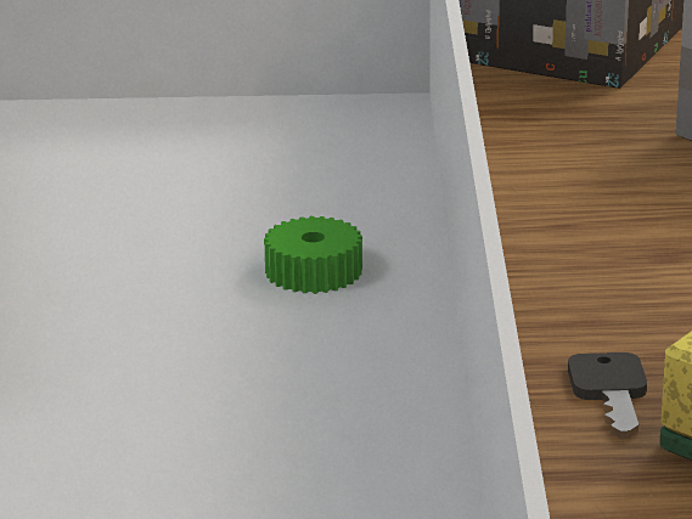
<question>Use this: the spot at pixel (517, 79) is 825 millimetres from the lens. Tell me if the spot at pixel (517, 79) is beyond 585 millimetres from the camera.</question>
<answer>Yes.</answer>
